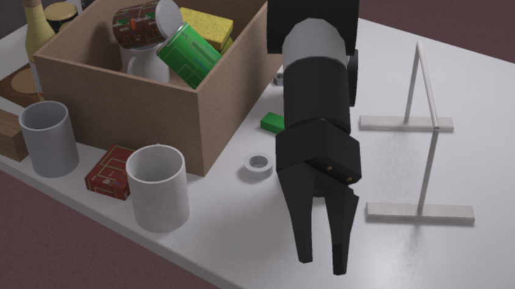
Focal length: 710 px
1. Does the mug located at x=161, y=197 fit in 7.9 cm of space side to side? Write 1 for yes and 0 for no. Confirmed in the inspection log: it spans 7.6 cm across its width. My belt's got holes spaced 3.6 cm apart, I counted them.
1
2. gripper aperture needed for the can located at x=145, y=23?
6.5 cm
